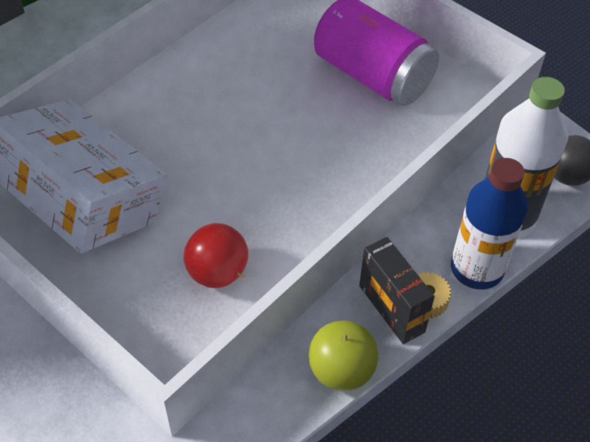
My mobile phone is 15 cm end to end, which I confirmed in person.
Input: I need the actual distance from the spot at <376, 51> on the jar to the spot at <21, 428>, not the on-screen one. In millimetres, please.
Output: About 563 millimeters, straight-line.
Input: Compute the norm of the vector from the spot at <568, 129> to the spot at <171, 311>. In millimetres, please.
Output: Around 521 millimeters.
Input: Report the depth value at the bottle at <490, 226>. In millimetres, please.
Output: About 874 millimeters from the camera.
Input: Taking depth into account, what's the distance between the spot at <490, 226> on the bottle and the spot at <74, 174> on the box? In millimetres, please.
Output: Close to 412 millimeters.
